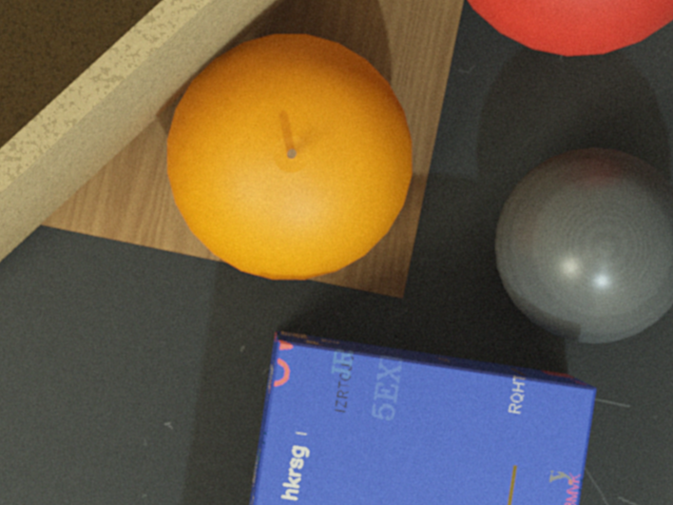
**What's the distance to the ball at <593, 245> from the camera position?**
30 inches

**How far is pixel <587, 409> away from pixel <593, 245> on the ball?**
1.8 inches

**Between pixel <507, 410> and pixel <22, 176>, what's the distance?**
7.9 inches

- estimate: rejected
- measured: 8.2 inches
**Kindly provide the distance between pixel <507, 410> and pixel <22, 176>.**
8.2 inches

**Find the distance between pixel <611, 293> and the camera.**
31.3 inches

